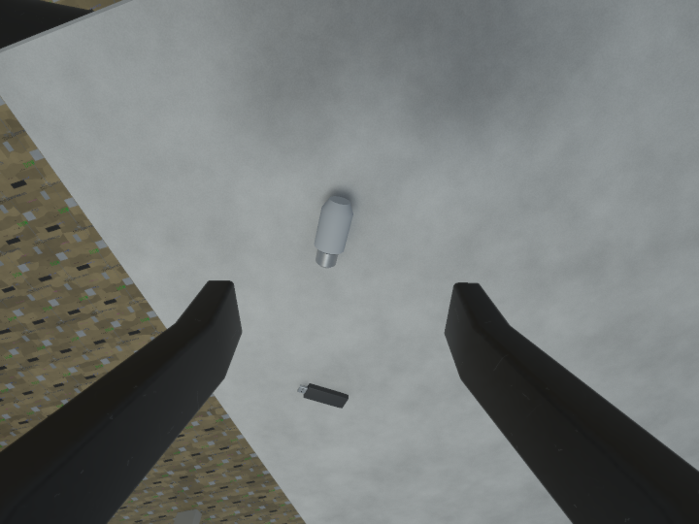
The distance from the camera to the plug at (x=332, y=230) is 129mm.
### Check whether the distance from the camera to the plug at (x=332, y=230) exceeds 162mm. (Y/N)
N

